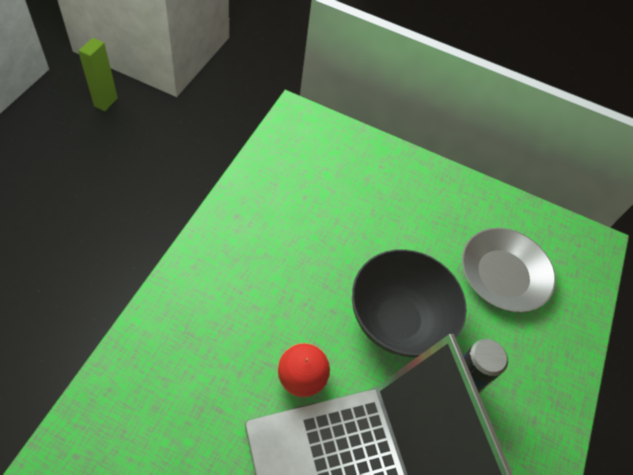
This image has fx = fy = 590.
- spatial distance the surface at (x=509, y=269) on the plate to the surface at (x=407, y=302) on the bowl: 20.4 cm
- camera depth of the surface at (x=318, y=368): 83.5 cm
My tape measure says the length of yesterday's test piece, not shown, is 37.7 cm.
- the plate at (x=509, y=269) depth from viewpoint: 103.7 cm
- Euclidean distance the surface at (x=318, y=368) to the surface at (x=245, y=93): 182.2 cm
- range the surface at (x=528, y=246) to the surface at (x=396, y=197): 25.4 cm
